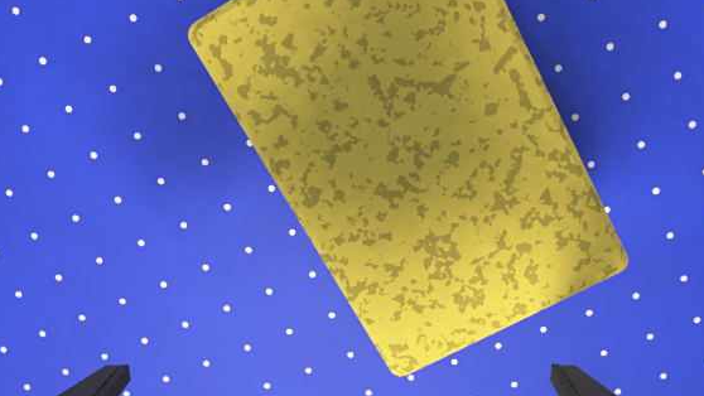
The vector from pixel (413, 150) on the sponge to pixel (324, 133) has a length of 2 cm.
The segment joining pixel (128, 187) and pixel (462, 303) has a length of 11 cm.
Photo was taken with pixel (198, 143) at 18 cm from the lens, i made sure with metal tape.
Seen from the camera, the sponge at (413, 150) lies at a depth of 14 cm.
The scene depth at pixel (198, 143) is 18 cm.
